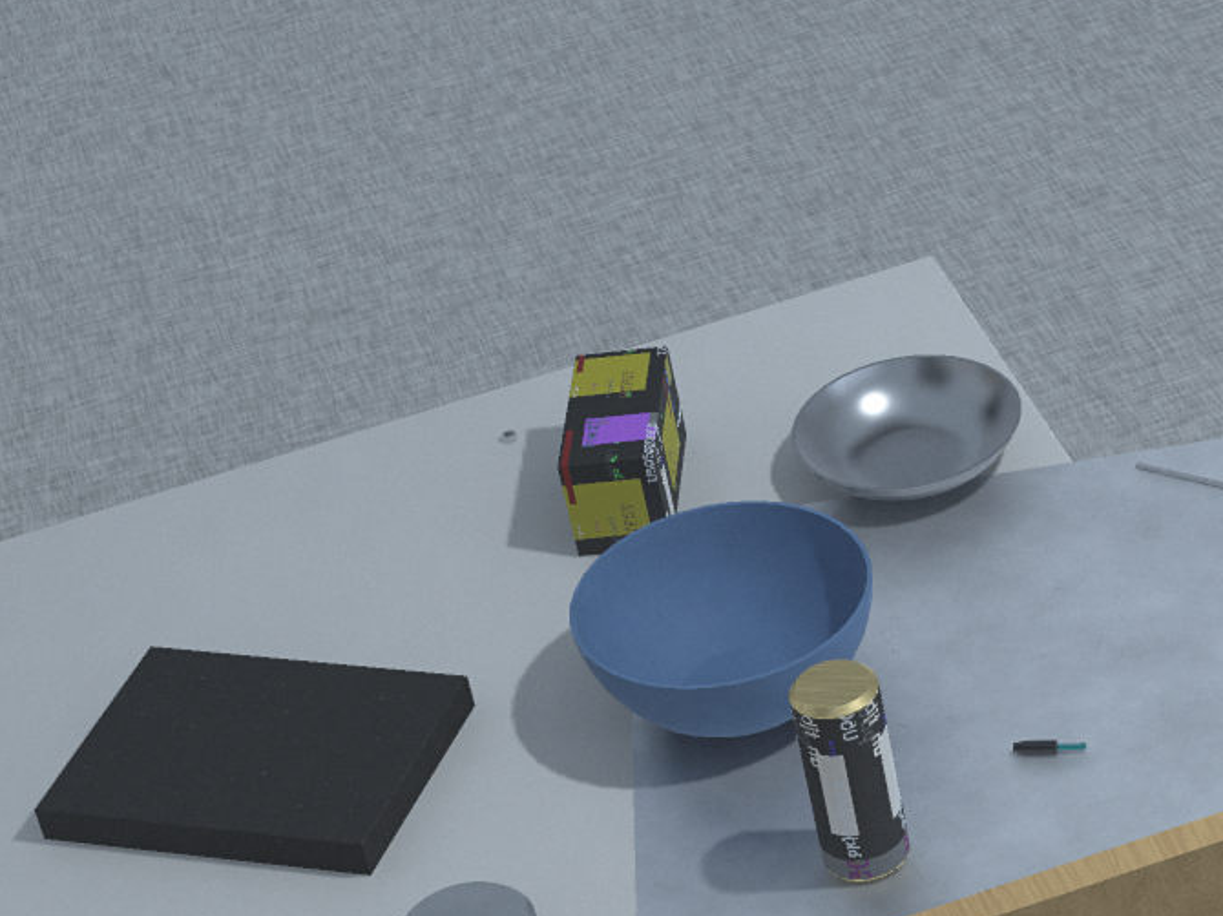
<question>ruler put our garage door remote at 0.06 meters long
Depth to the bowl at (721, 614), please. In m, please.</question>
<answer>~2.73 meters.</answer>
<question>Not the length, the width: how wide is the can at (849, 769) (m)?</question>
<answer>~0.05 meters.</answer>
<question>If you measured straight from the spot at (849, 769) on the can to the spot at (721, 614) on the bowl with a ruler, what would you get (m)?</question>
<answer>~0.29 meters.</answer>
